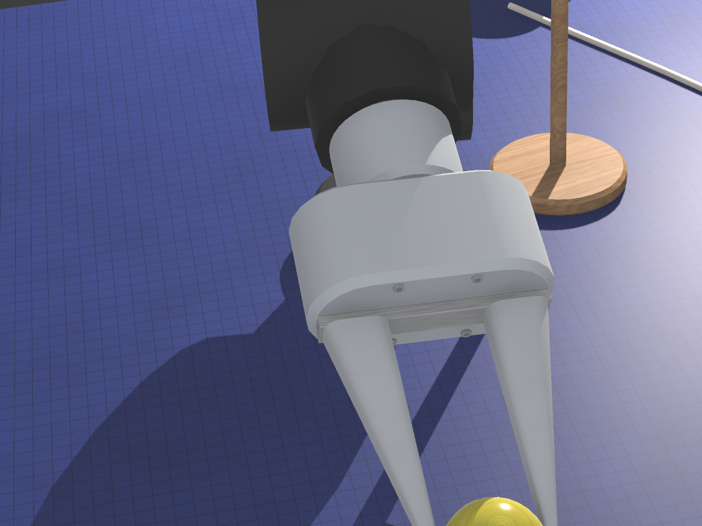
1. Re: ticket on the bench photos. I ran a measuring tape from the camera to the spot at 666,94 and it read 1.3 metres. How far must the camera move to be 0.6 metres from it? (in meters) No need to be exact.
0.7 metres
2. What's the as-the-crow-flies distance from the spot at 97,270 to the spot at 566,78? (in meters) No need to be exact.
0.37 metres
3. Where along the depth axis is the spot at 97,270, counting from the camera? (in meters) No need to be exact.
1.14 metres
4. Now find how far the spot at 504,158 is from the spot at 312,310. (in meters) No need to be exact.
0.55 metres
